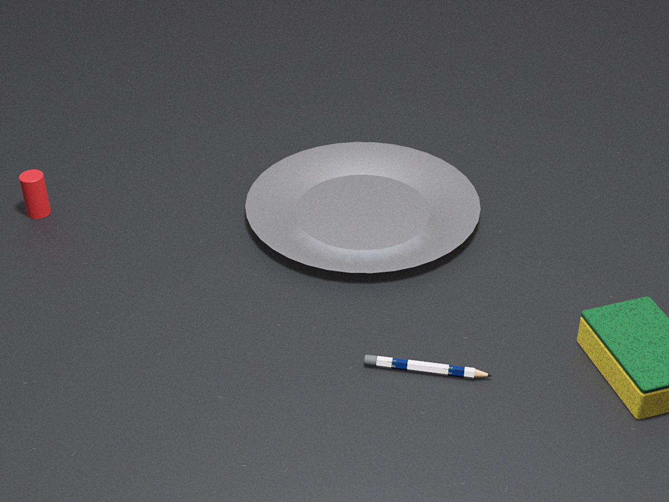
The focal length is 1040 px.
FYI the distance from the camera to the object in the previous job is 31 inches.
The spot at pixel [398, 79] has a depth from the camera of 56.9 inches.
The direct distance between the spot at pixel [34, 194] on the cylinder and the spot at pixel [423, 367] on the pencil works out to 19.3 inches.
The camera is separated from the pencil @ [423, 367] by 37.8 inches.
